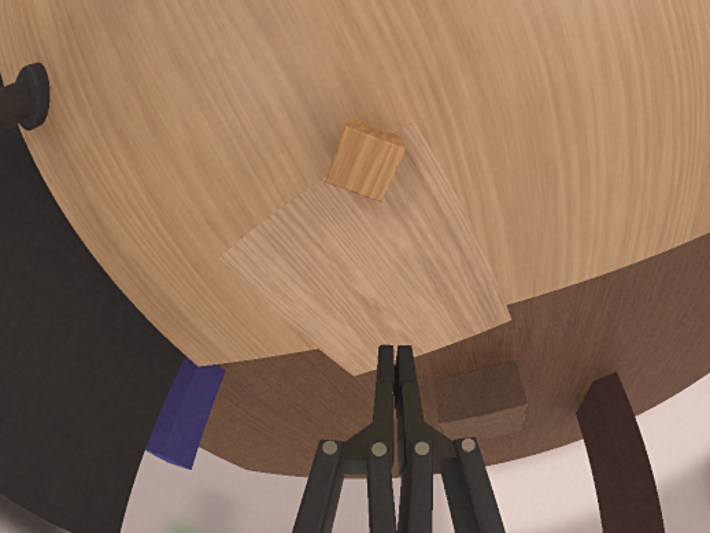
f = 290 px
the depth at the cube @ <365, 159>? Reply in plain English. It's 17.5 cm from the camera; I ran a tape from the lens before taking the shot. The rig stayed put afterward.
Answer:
From what you told me, 17.5 cm.
